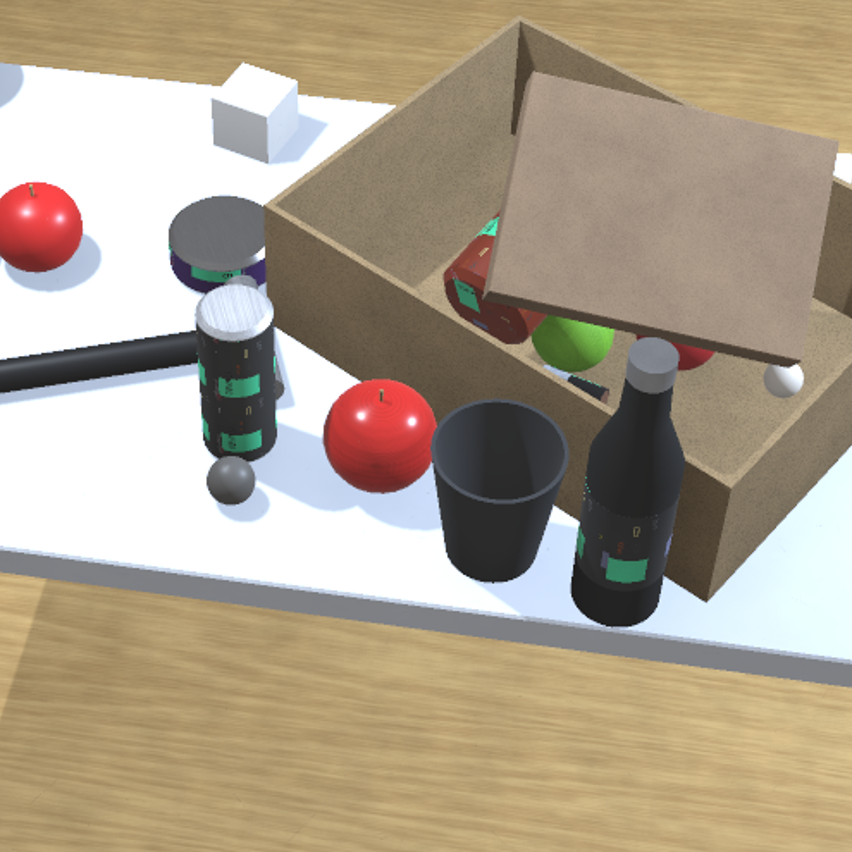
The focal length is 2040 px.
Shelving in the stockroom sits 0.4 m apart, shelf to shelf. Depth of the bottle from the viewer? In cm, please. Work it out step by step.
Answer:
True size ≈ 5.8 cm
Opposite edges: (585, 475), (679, 489)
Apparent size = √((679 − 585)² + (489 − 475)²) = 95 px
Distance = focal length × true size / apparent size = 2040 × 5.8 / 95 = 124.5 cm
